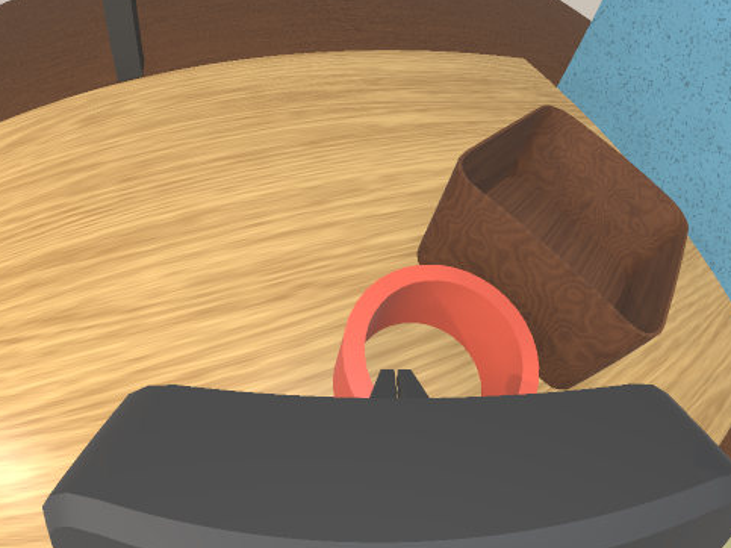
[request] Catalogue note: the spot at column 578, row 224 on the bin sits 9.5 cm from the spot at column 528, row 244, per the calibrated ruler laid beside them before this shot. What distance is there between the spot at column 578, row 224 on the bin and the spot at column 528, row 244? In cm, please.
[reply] 9.5 cm
